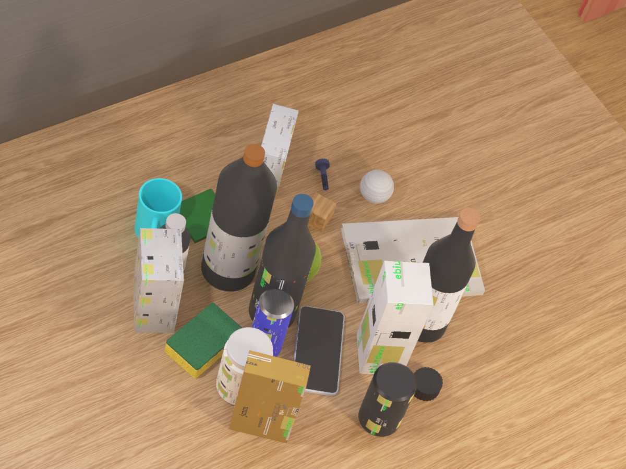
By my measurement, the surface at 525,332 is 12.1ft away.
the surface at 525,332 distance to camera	12.1ft
